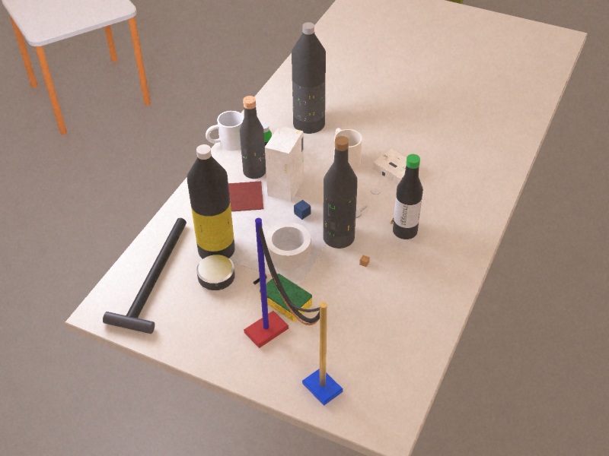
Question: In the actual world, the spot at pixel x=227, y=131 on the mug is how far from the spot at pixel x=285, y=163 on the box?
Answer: In the real scene, the spot at pixel x=227, y=131 on the mug and the spot at pixel x=285, y=163 on the box are separated by 0.25 m, point to point.

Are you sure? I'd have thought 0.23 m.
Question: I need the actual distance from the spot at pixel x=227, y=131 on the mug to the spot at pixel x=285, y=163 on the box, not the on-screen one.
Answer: The spot at pixel x=227, y=131 on the mug and the spot at pixel x=285, y=163 on the box are 0.25 m apart.

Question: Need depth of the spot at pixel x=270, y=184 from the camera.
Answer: The camera is separated from the spot at pixel x=270, y=184 by 2.03 m.

